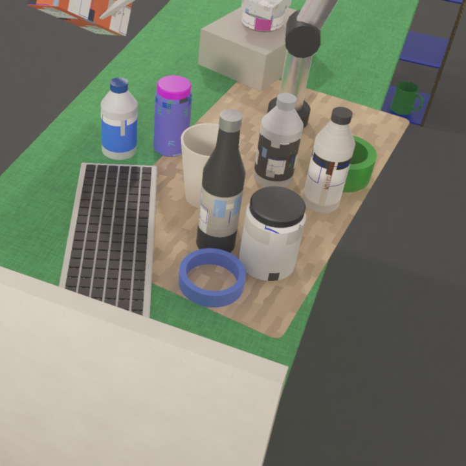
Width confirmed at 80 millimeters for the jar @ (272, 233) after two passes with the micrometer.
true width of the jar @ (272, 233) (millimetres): 80
